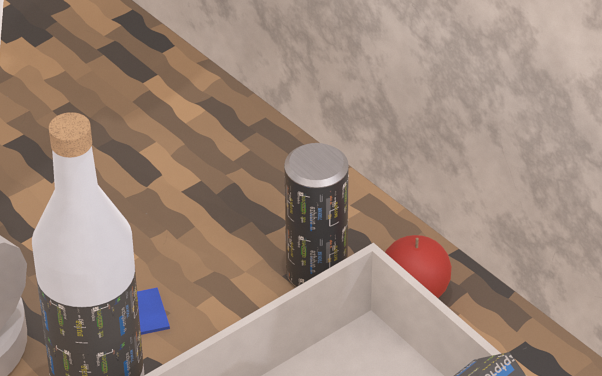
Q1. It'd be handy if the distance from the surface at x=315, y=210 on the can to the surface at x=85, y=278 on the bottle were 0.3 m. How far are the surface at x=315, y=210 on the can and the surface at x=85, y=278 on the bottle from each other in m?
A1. That's roughly 0.24 m.

